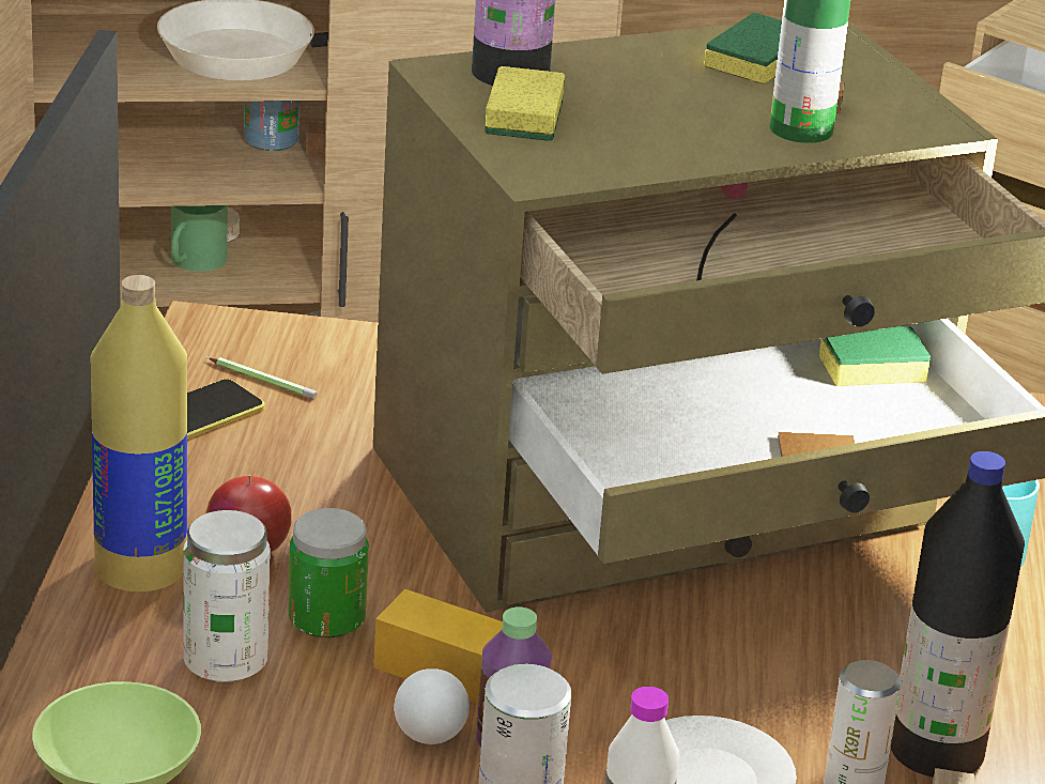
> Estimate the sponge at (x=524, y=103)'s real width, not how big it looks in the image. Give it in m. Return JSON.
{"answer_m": 0.07}
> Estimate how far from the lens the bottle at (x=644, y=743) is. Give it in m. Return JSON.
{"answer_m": 2.16}
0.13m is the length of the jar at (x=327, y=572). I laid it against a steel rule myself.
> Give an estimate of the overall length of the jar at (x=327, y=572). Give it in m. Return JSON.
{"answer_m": 0.13}
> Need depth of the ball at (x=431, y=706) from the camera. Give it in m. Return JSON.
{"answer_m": 2.54}
